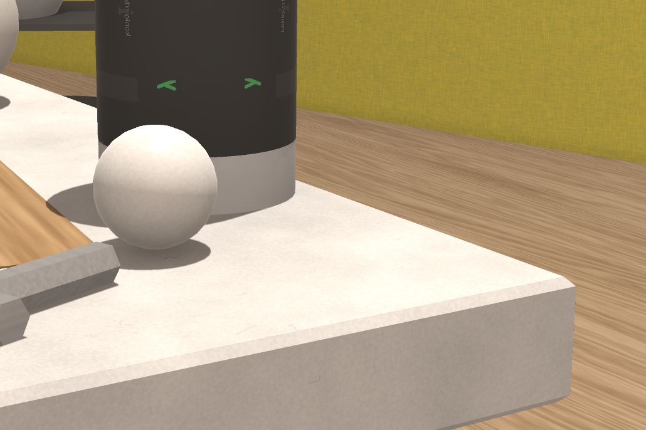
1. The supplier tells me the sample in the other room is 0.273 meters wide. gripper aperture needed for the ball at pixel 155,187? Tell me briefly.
The width across the ball at pixel 155,187 works out to 0.028 meters.
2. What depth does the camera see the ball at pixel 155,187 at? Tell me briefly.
The ball at pixel 155,187 is at a depth of 0.331 meters.
